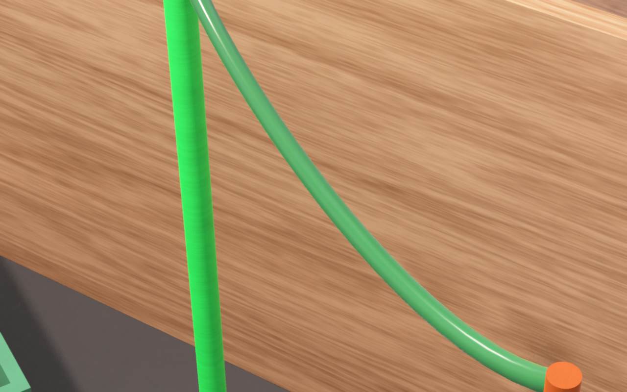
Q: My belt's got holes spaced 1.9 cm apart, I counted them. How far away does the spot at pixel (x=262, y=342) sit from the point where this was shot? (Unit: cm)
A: 132.6
